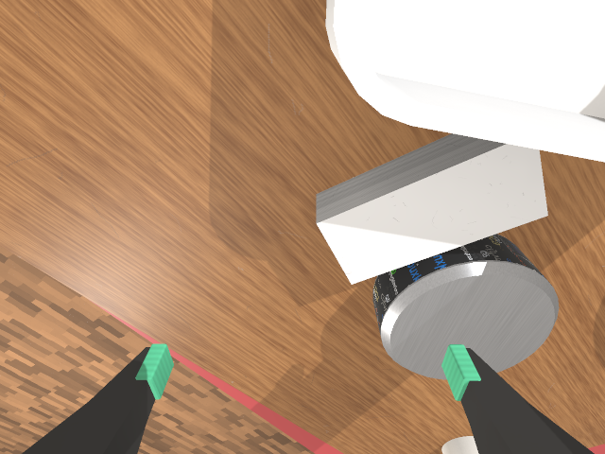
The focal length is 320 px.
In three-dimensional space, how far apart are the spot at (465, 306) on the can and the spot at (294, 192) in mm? 97
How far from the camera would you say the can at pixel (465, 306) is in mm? 148
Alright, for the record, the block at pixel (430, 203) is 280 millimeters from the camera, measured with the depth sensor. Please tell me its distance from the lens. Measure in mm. 280
